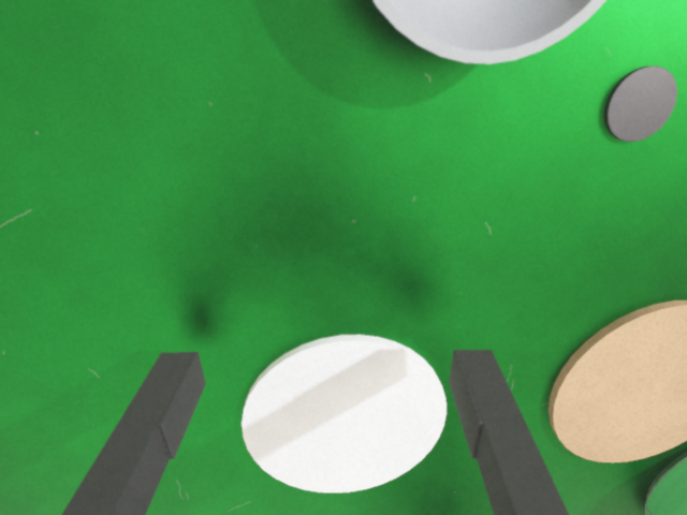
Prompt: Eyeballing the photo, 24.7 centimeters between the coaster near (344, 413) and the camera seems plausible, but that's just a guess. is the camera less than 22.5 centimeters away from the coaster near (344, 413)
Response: yes

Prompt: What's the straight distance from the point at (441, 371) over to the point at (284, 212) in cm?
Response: 10.1 centimeters

